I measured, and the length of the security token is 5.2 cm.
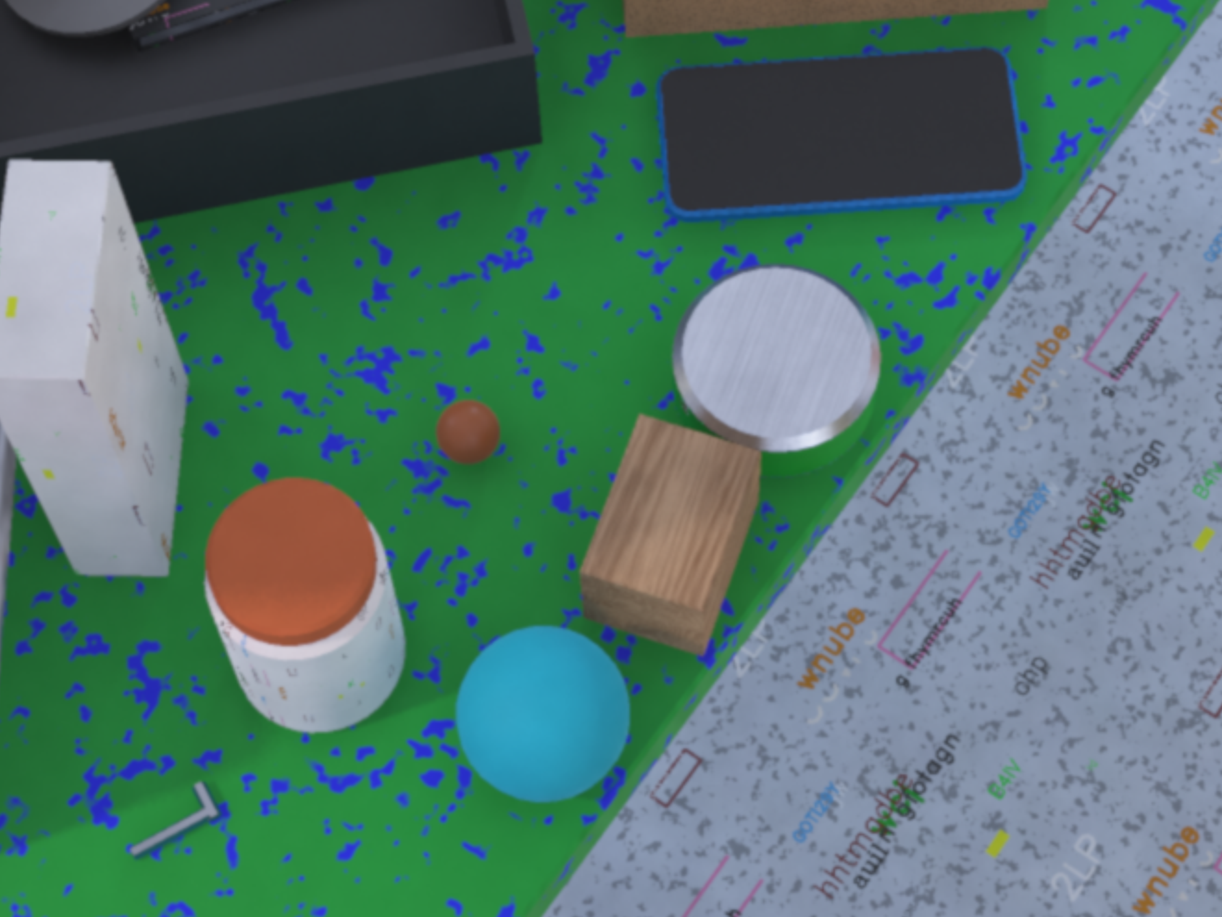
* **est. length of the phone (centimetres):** 15.5
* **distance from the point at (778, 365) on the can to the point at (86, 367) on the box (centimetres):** 30
